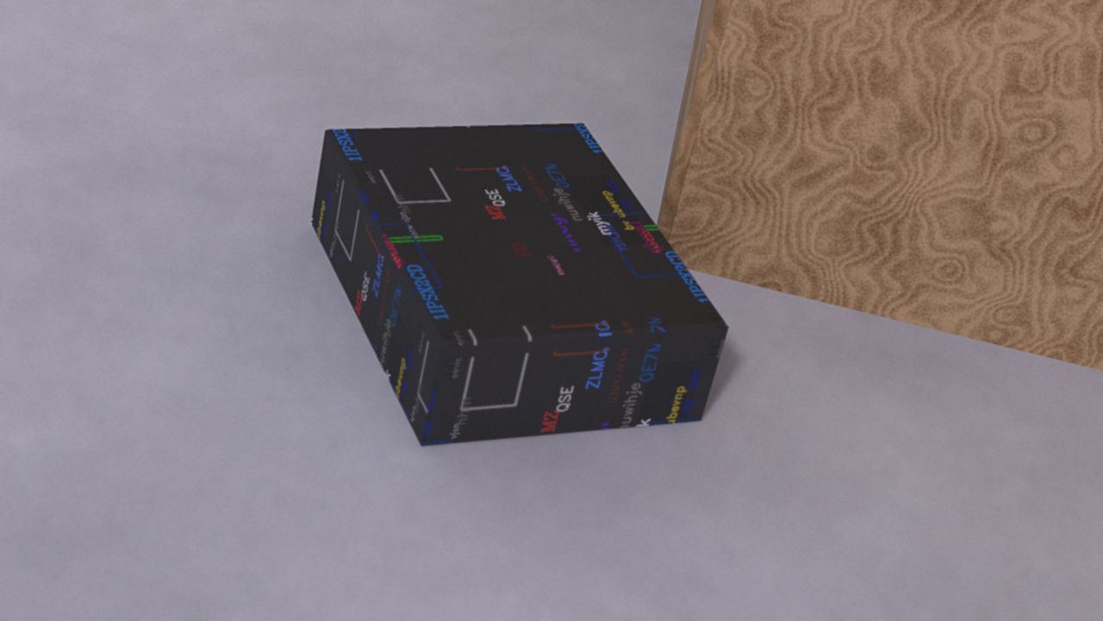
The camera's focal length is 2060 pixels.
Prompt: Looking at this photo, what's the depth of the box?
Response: About 474 millimeters.

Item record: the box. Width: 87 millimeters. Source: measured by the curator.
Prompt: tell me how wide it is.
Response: 87 millimeters.

